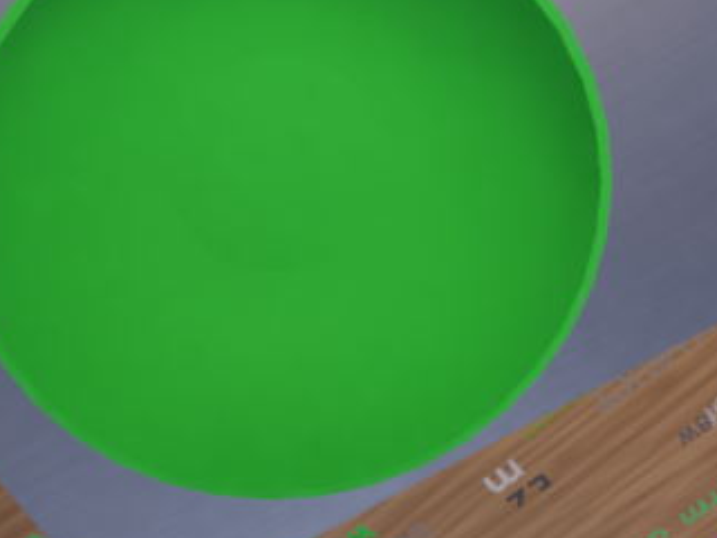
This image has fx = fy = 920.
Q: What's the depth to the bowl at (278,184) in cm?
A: Somewhere near 29.2 cm.
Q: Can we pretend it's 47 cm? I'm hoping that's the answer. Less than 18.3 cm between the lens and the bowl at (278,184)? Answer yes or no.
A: no
